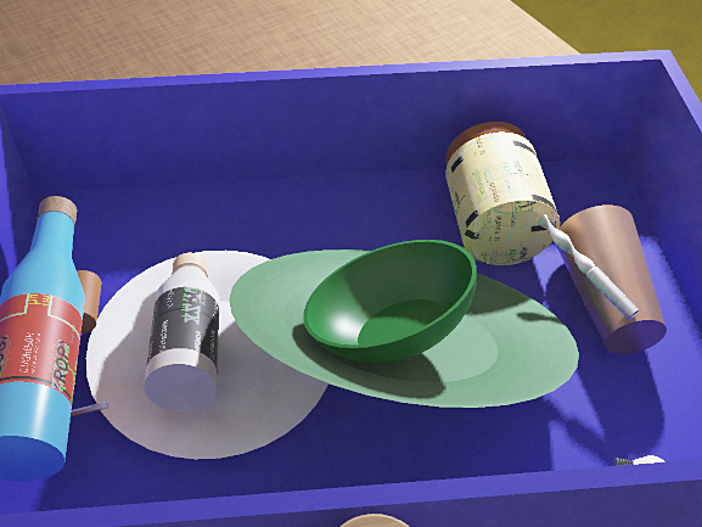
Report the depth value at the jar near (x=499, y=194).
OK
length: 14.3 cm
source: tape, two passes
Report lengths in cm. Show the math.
Real span ≈ 14.3 cm (from the question)
Endpoints: (473, 127), (522, 261)
Span in the image = sqrt((522 - 473)^2 + (261 - 127)^2) = 143 px
Focal length ≈ 820 px
Depth = focal length * real span / span in the image = 820 * 14.3 / 143 = 82.0 cm
